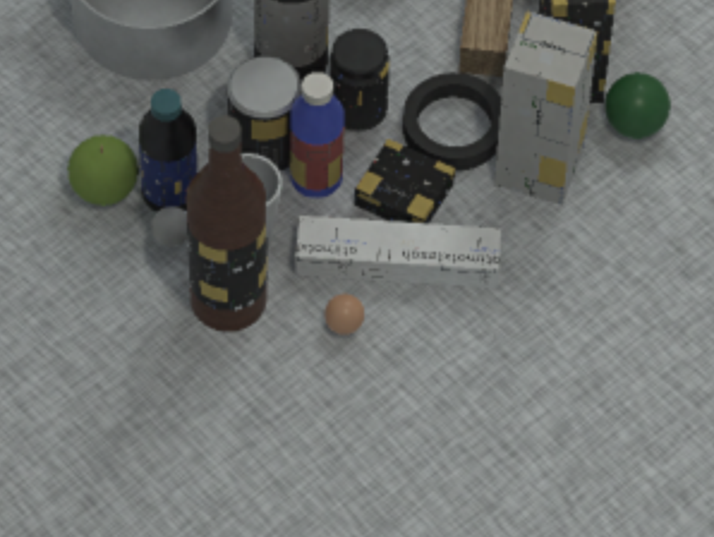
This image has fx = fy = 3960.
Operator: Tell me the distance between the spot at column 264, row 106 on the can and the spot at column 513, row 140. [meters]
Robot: 0.25 m
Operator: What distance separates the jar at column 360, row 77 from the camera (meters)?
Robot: 3.94 m
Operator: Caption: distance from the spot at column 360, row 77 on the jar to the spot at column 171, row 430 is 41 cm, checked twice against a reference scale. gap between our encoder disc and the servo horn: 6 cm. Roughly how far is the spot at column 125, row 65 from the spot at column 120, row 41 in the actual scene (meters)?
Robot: 0.04 m
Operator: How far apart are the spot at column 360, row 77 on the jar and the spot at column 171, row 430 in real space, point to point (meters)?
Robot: 0.41 m
